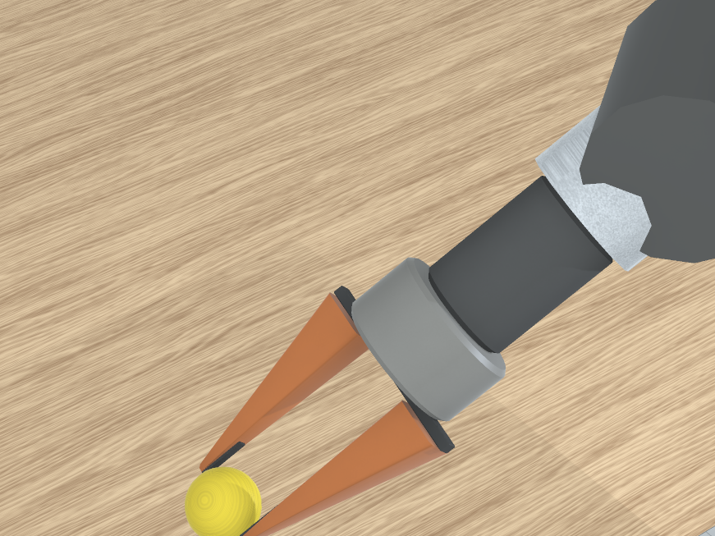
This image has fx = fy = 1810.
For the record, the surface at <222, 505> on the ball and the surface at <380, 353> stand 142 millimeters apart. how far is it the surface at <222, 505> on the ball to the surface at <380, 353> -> 142 millimeters
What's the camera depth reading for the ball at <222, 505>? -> 1103 millimeters
